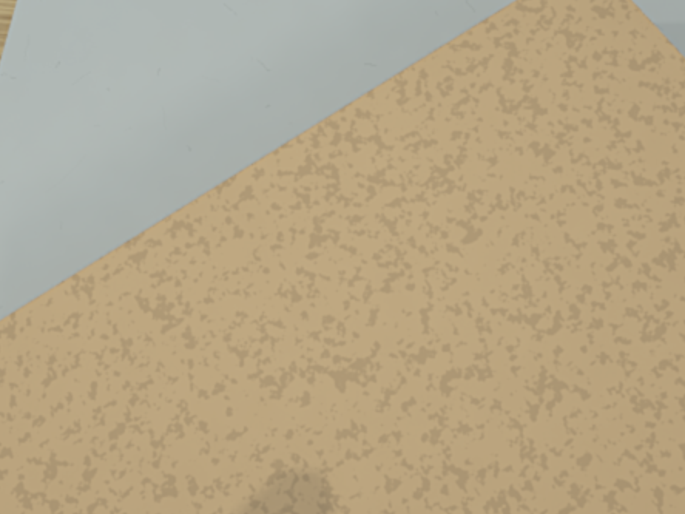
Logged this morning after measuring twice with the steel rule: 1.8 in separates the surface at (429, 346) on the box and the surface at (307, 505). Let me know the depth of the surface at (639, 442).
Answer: 6.9 in
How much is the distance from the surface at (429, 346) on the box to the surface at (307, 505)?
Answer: 1.8 in
